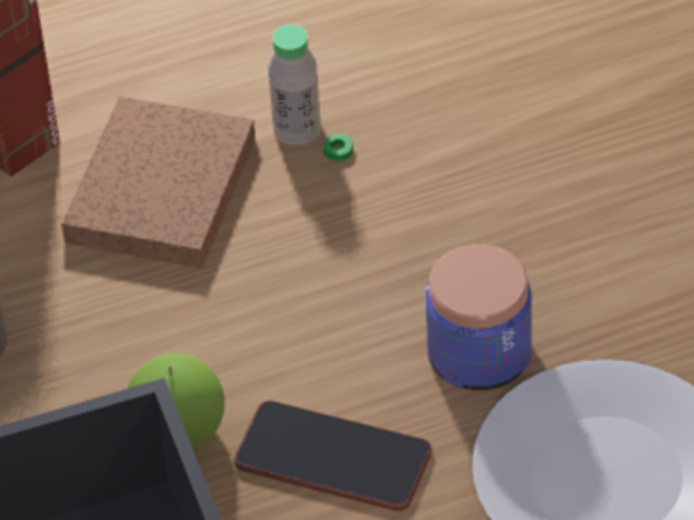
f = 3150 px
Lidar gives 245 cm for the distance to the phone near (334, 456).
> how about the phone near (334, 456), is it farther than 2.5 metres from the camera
no
